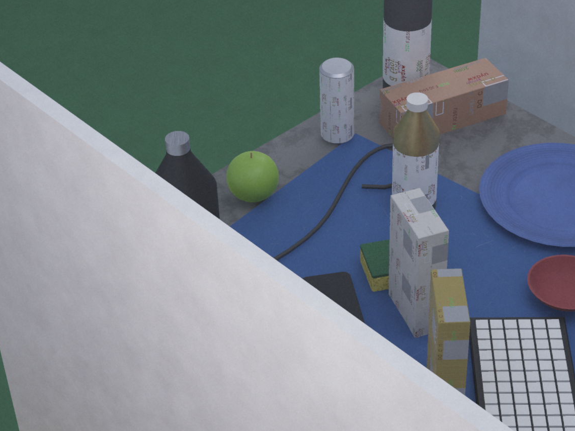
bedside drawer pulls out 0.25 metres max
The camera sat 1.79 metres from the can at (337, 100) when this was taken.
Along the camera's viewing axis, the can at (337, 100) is 1.79 metres out.
